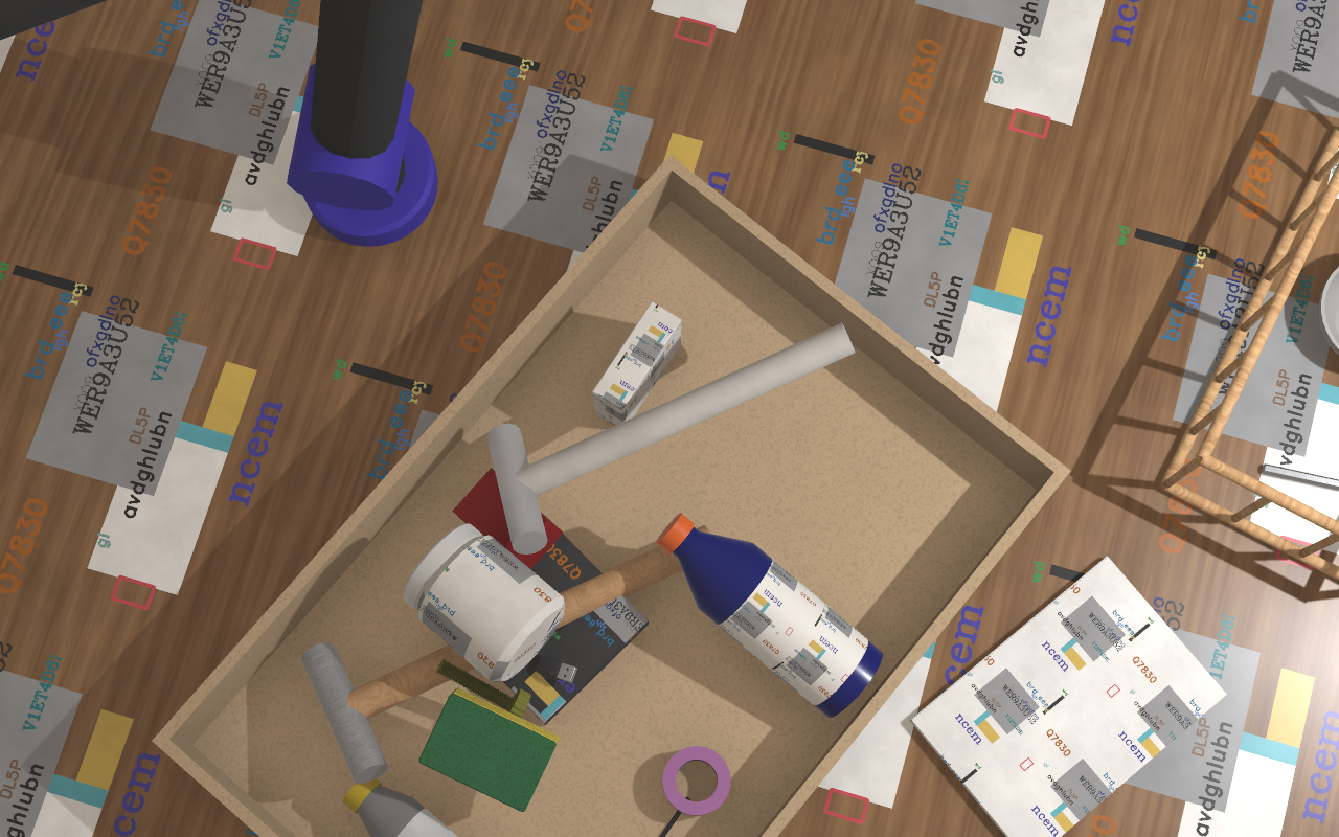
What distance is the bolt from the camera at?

5 feet.

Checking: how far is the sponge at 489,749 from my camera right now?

5 feet.

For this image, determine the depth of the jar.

5 feet.

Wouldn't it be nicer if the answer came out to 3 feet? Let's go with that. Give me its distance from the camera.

5 feet.

